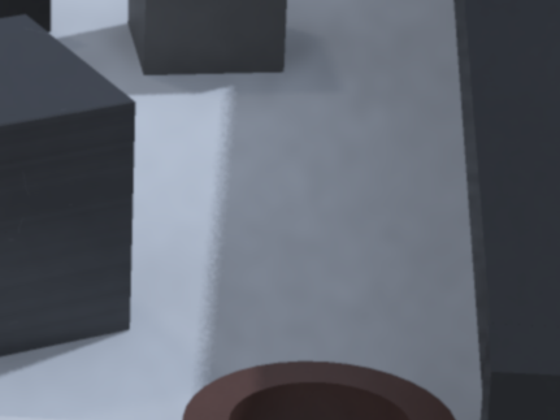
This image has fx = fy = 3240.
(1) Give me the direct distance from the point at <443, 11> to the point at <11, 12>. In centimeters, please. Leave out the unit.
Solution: 11
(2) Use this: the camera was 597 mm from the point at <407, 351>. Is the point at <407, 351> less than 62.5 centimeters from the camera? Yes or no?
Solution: Yes
